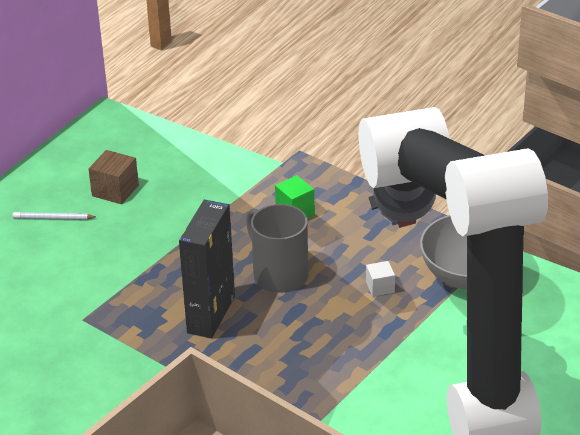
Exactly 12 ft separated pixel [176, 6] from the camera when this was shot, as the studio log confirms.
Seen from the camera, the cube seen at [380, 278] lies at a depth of 6.1 ft.
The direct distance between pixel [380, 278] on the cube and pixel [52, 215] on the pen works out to 1.4 ft.
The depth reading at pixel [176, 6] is 12 ft.
